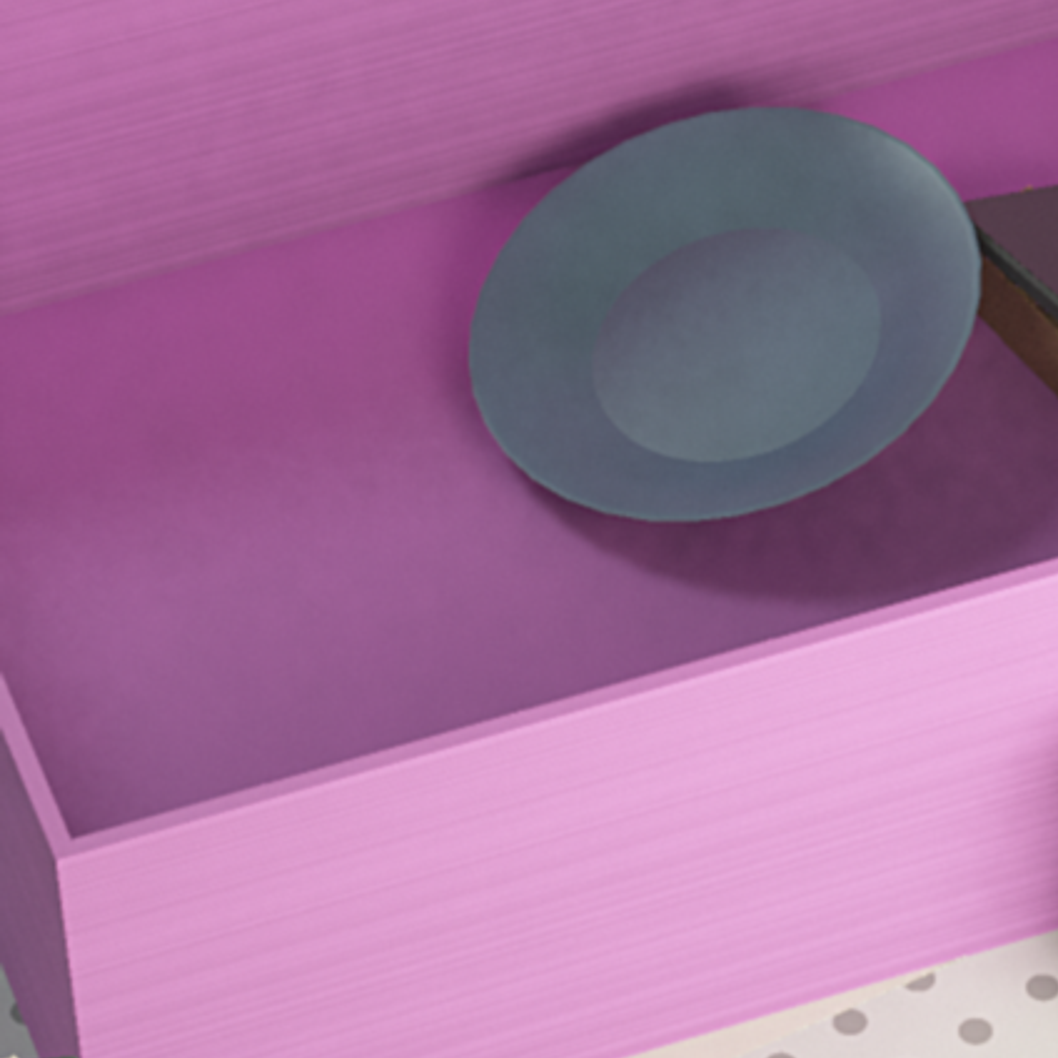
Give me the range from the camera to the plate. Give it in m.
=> 2.46 meters.
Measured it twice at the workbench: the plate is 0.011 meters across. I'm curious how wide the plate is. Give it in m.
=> That 0.011 meters doesn't fit this picture. I'd estimate 0.18 meters.
